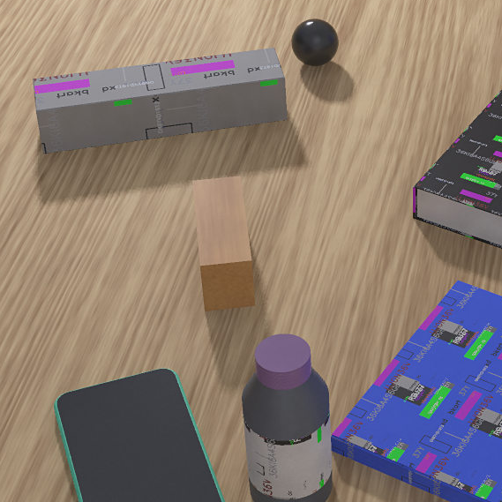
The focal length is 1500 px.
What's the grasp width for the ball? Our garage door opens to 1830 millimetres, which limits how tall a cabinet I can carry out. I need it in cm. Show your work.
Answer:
Distance from the camera ≈ 120.9 cm
Edges: (291, 42), (338, 42)
Span in the image = 338 − 291 = 47 px
Real span = distance from the camera × span in the image / focal length = 120.9 × 47 / 1500 = 3.8 cm
